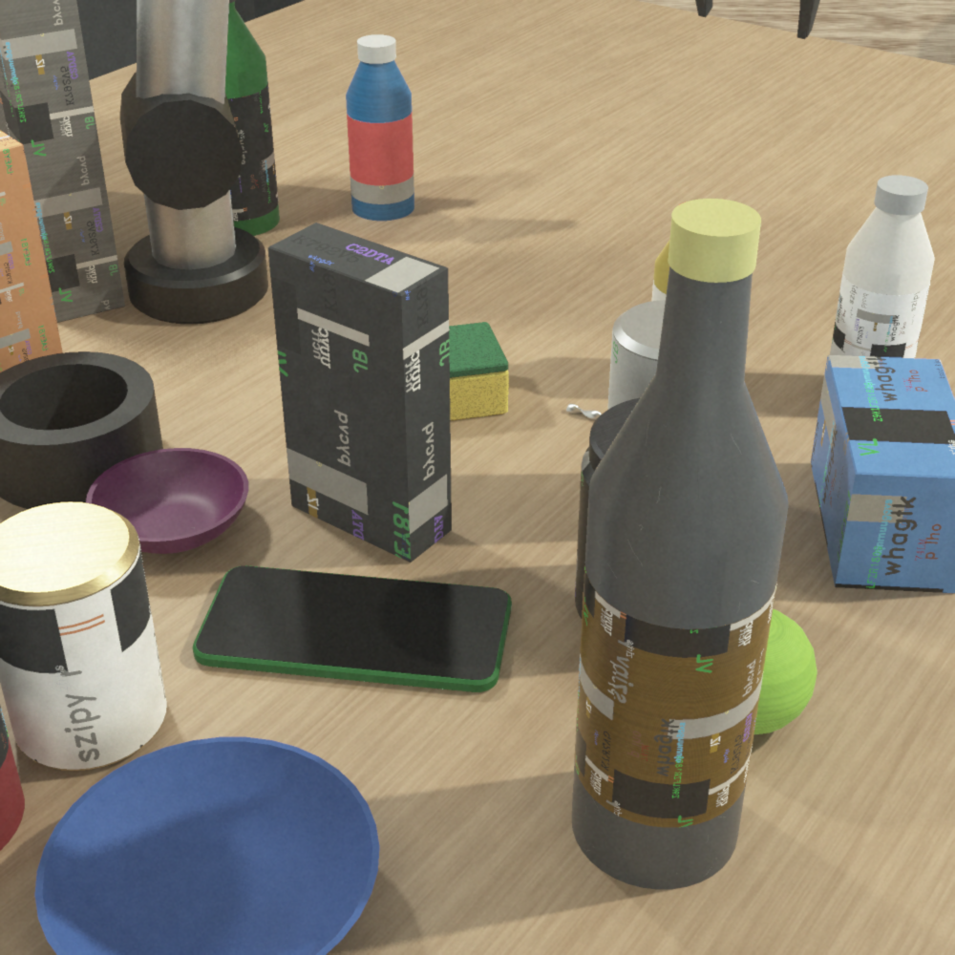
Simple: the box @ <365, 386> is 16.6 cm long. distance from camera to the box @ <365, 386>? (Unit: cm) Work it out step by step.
Real span = 16.6 cm (given)
Edge pixels: (357, 237), (361, 539)
Span in pixels = √((361 - 357)² + (539 - 237)²) = 302 px
Focal length ≈ 1440 px
Depth = focal length · real span / span in pixels = 1440 · 16.6 / 302 = 79.2 cm
